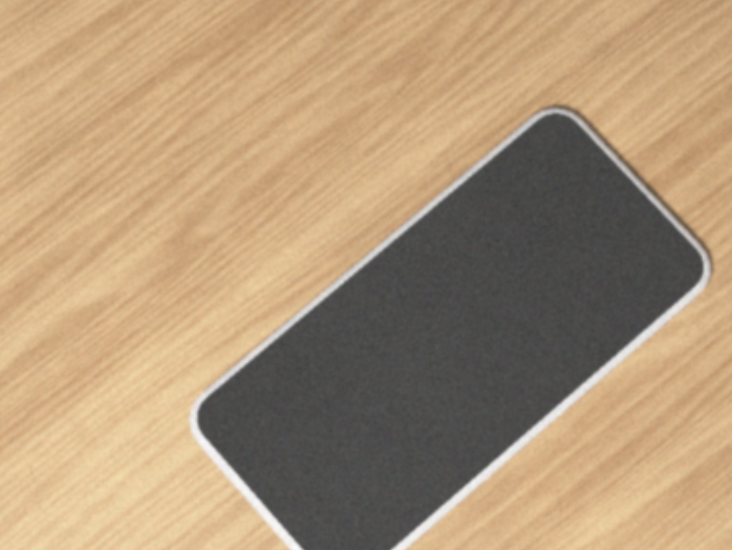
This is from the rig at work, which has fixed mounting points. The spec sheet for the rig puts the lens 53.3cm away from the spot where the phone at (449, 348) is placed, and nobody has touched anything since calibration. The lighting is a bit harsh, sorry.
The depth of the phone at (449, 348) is 53.3cm.
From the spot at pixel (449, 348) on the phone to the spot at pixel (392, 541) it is 4.5cm.
